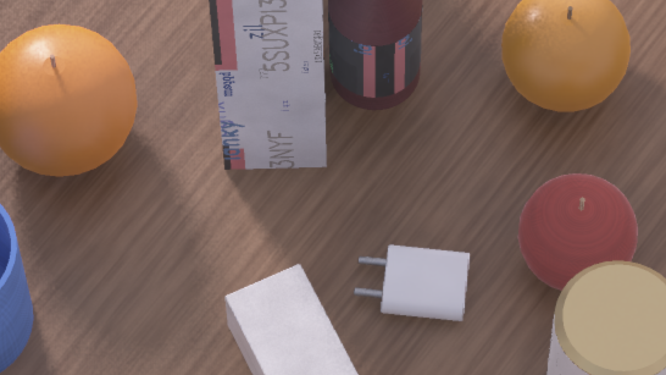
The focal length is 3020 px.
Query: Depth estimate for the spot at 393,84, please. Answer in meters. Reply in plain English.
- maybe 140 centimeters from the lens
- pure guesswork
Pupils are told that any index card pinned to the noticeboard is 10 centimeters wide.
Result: Around 1.67m.
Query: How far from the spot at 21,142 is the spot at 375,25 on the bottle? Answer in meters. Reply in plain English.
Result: My estimate is 0.2m.
